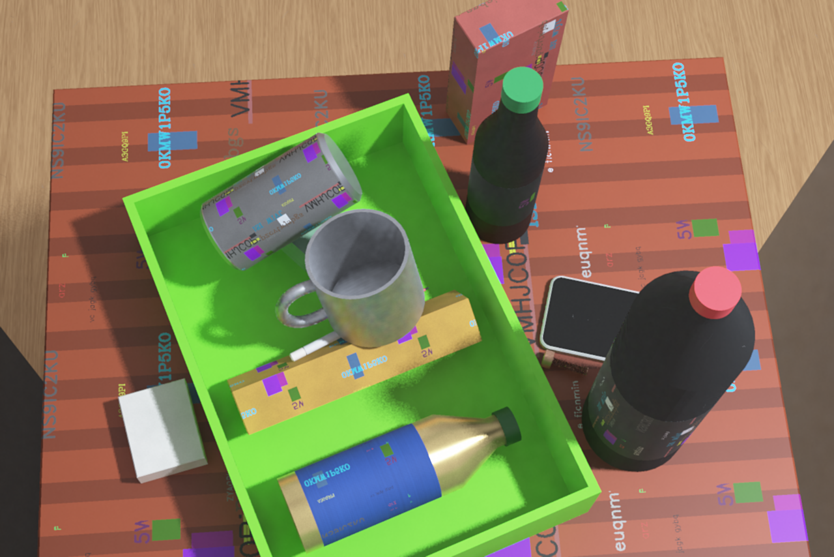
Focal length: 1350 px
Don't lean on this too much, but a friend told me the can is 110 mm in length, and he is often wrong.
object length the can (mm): 129
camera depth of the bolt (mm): 1148
